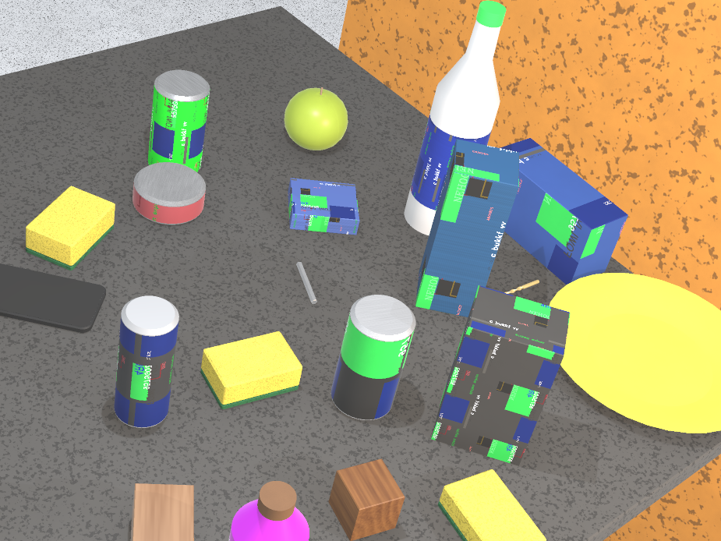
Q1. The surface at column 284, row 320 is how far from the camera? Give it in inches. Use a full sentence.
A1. Measured from the camera, the surface at column 284, row 320 is 52.1 in away.

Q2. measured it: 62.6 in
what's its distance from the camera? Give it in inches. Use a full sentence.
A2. The scene depth at the surface at column 284, row 320 is 62.6 in.

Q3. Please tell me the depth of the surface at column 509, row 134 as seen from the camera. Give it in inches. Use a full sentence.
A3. The range from the camera to the surface at column 509, row 134 is 85.4 in.

